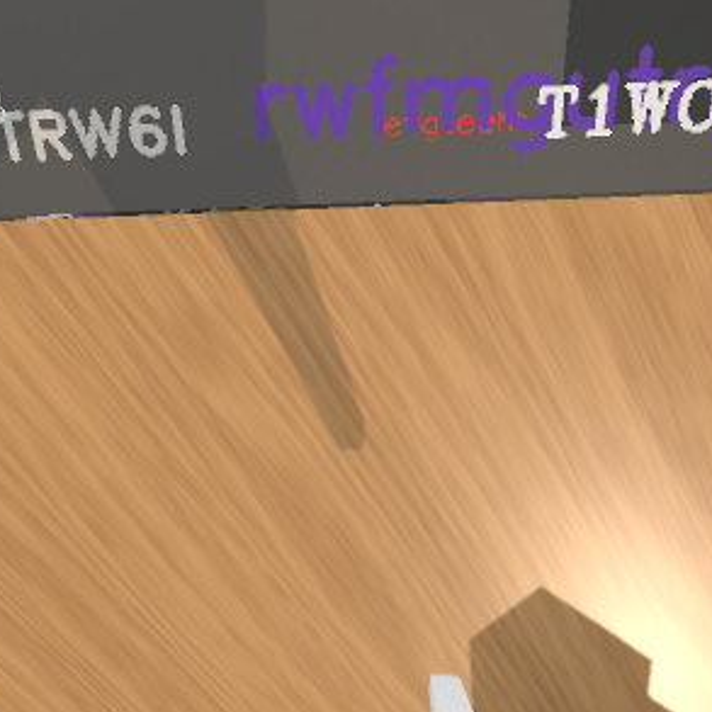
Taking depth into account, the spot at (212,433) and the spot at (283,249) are 3.4 centimeters apart.
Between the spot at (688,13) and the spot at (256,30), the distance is 4 centimeters.
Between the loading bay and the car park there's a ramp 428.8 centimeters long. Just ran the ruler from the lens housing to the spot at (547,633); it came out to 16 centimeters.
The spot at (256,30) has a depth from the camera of 7.8 centimeters.
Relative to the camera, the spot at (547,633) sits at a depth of 16 centimeters.
